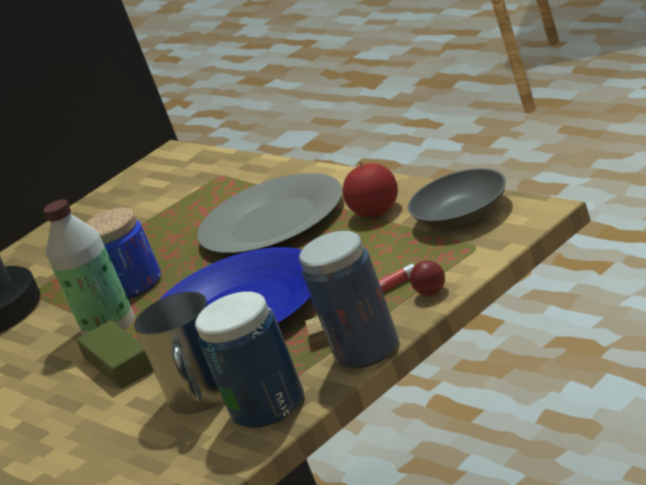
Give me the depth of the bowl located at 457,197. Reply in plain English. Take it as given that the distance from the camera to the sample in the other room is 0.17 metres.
About 2.1 metres from the camera.
